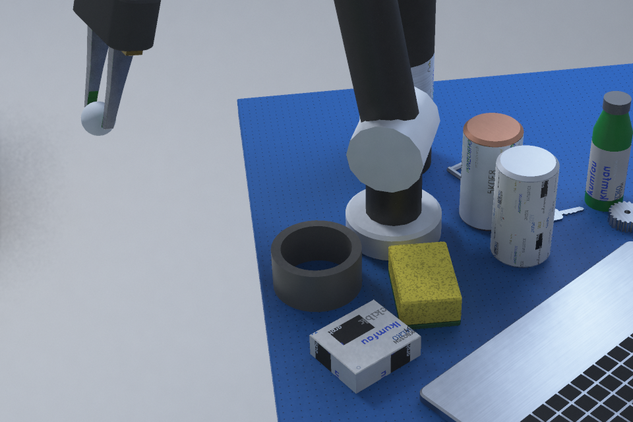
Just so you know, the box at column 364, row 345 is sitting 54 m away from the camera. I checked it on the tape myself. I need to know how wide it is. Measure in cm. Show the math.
54 m can't be right, so I'll go by the picture.
Depth ≈ 118.4 cm
Opposite edges: (327, 367), (403, 322)
Size in the image = sqrt((403 - 327)^2 + (367 - 322)^2) = 88 px
Focal length ≈ 1190 px
Real size = depth * size in the image / focal length = 118.4 * 88 / 1190 = 8.8 cm
